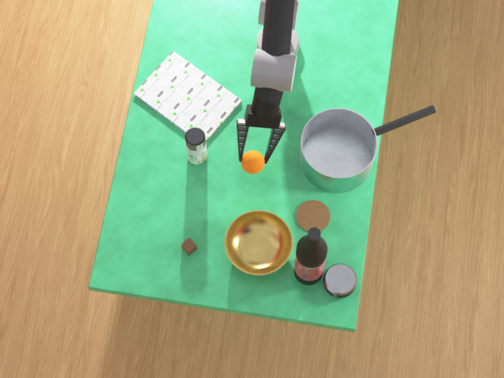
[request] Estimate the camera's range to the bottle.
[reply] 2.62 m
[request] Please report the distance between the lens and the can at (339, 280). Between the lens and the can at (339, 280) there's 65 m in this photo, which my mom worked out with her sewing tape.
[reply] 65 m can't be right. It looks like about 2.78 m.
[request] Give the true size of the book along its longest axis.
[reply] 0.25 m
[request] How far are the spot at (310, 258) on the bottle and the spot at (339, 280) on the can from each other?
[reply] 0.19 m
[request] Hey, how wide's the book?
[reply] 0.17 m
